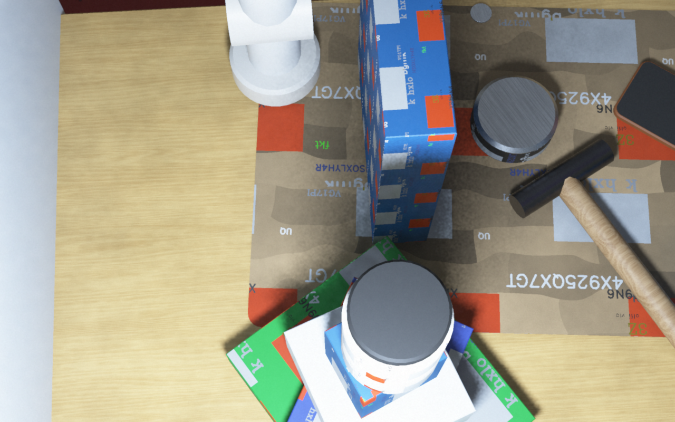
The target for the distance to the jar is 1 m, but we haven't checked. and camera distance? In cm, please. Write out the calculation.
Physical span ≈ 7.3 cm
Edge pixels: (344, 300), (443, 351)
Span in the image = √((443 - 344)² + (351 - 300)²) = 111 px
Focal length ≈ 1060 px
Distance = focal length · physical span / span in the image = 1060 · 7.3 / 111 = 69.7 cm
